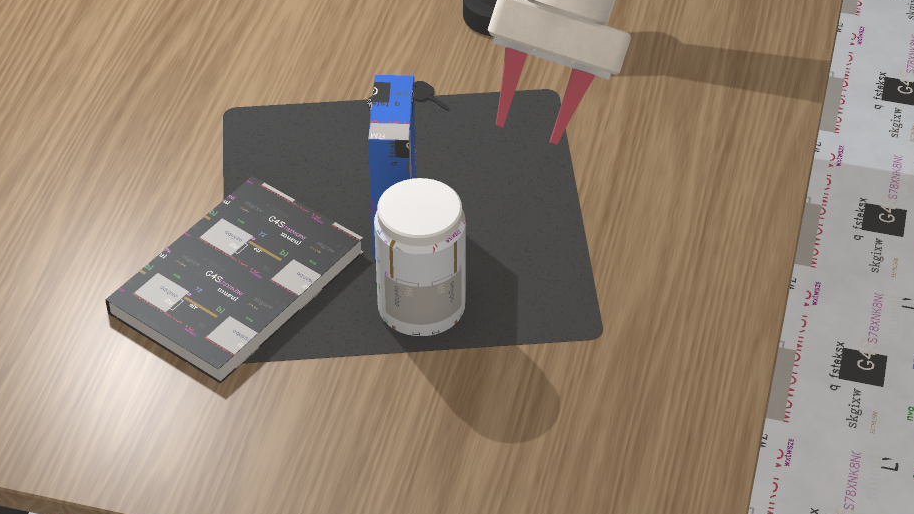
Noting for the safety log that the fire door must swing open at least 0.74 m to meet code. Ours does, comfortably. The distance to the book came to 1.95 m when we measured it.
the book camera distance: 1.95 m
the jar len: 0.16 m
